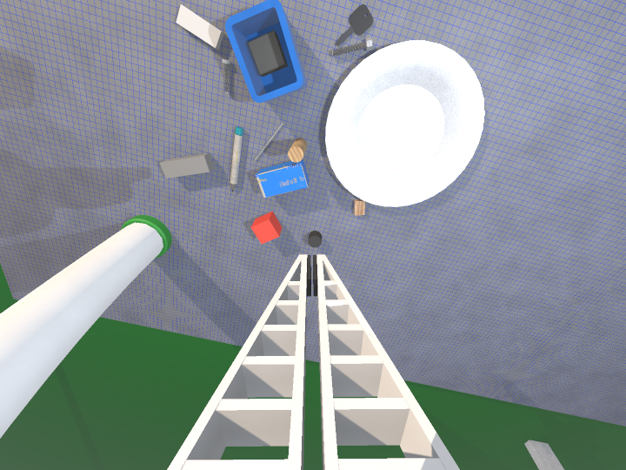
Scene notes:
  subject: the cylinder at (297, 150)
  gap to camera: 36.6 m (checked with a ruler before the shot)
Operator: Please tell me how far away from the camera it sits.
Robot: That 36.6 m doesn't fit this picture. I'd estimate 36.6 centimeters.
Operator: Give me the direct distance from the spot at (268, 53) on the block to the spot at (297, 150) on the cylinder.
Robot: About 13.3 centimeters apart.
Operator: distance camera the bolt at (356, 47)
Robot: That's 36.9 centimeters.
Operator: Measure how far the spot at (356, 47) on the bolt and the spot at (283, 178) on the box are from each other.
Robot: roughly 21 centimeters
